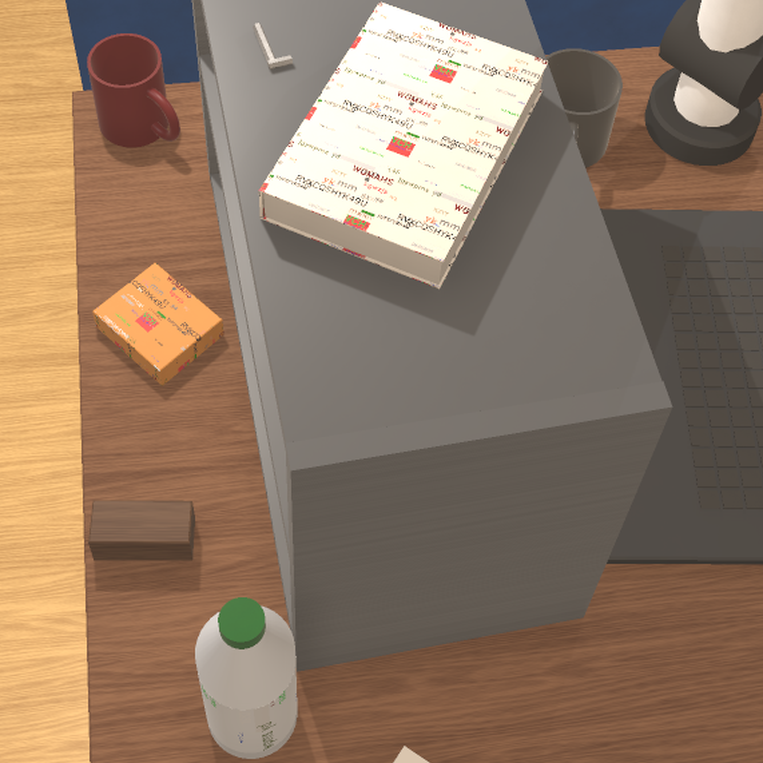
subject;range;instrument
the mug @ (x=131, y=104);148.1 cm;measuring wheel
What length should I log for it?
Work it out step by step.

Distance ≈ 148.1 cm (your figure)
Opposite edges: (121, 33), (143, 144)
Apparent size = √((143 − 121)² + (144 − 33)²) = 113 px
Focal length ≈ 1440 px
Physical size = distance × apparent size ÷ focal length = 148.1 × 113 ÷ 1440 = 11.6 cm
